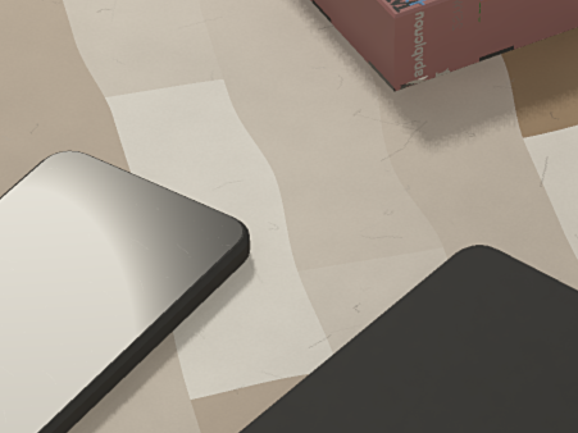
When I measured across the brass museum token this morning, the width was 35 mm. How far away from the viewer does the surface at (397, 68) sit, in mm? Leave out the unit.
1153
